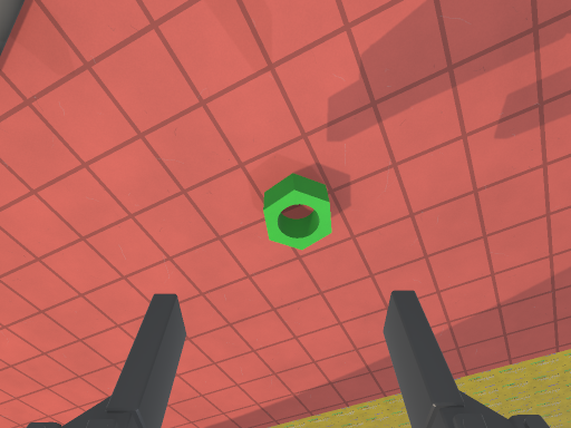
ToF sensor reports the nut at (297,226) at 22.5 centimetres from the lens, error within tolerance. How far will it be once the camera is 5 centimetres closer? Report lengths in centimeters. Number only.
17.5

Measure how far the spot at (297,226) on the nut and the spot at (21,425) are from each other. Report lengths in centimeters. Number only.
39.8

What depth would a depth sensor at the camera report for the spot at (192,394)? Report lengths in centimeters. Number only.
35.2

